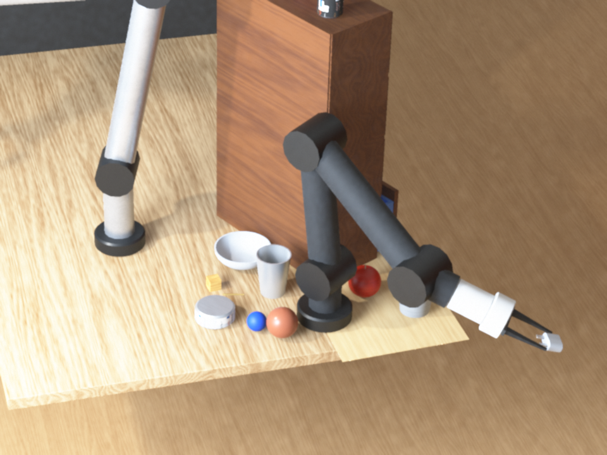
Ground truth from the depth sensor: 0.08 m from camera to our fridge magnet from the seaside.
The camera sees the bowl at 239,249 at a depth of 4.08 m.
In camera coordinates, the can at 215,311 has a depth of 3.83 m.
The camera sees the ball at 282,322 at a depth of 3.78 m.
